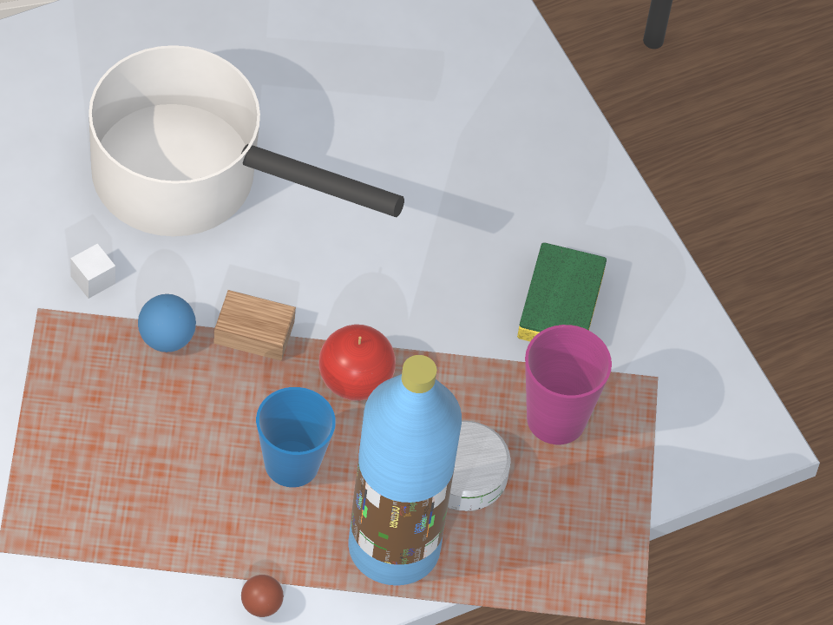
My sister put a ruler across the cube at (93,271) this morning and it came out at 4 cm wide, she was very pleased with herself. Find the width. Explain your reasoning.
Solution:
Physical span = 4.0 cm, as given
No estimate is needed, so the answer is 4.0 cm.
